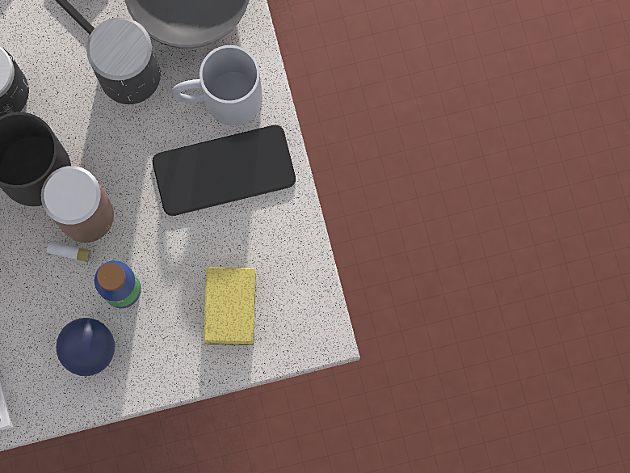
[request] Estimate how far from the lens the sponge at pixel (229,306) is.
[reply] That's 172cm.
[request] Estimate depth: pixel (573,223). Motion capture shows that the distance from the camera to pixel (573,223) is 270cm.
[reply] Based on your figure, 270cm.
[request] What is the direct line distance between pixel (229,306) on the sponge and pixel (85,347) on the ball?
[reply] 17cm
